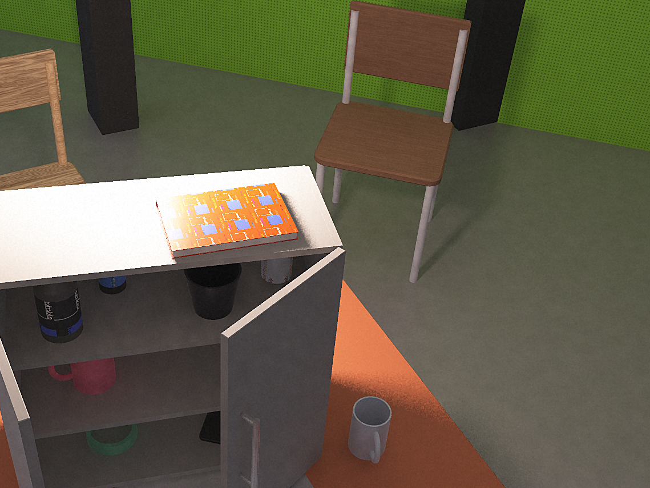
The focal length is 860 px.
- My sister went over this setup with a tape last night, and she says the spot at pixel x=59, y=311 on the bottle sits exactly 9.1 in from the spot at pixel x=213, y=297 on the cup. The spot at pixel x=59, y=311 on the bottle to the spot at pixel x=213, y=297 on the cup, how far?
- 9.1 in
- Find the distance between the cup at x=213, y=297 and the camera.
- 53.3 in
